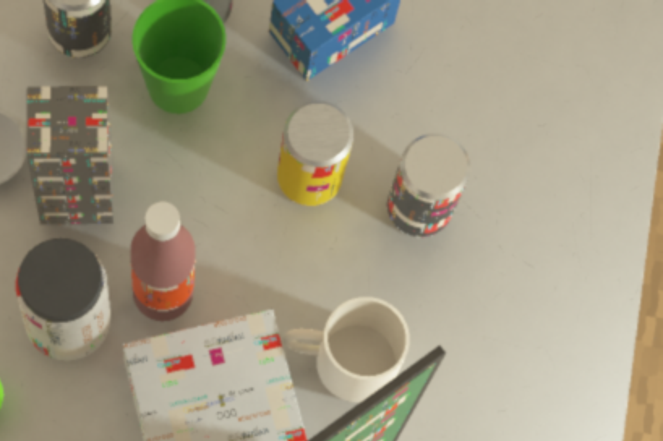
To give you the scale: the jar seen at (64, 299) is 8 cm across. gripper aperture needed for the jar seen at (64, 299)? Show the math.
Physical span ≈ 8.0 cm, as given
Answer: 8.0 cm
